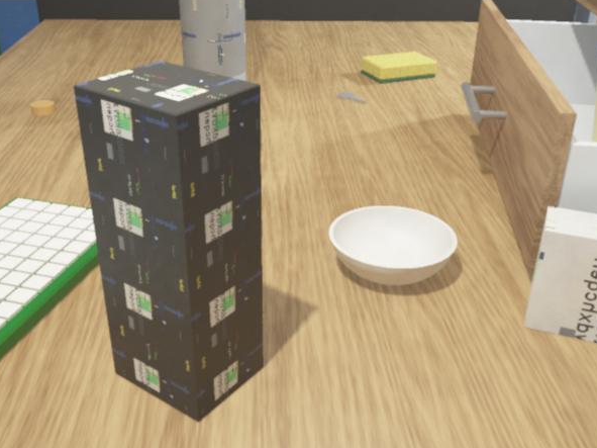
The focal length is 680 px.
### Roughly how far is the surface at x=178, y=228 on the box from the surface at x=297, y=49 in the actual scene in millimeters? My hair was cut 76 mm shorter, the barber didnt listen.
It's about 951 mm.

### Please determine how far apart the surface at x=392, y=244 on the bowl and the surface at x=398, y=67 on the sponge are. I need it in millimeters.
Roughly 531 mm.

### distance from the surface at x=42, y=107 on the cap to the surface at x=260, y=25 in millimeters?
About 626 mm, straight-line.

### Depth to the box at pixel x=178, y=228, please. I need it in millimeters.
Somewhere near 362 mm.

